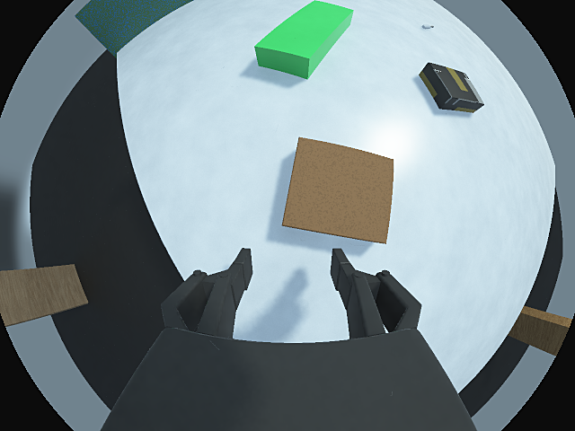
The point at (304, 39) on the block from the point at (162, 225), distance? My estimate is 24.9cm.
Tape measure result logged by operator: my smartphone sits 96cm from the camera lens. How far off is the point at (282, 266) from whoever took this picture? I'd estimate 15.5cm.
